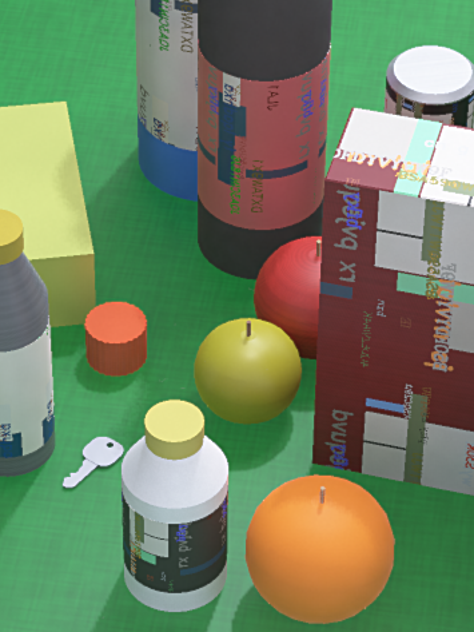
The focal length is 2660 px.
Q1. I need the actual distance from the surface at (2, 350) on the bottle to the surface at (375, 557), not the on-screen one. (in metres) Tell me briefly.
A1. roughly 0.23 m

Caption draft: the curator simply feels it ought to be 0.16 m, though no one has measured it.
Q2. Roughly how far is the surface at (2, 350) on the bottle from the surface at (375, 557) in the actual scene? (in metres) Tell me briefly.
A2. Somewhere around 0.23 m.

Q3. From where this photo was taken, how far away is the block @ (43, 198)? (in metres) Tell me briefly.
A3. Roughly 1.56 m.

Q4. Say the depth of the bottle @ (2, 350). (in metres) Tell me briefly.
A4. Close to 1.41 m.

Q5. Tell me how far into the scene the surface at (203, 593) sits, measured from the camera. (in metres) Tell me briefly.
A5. 1.4 m or so.

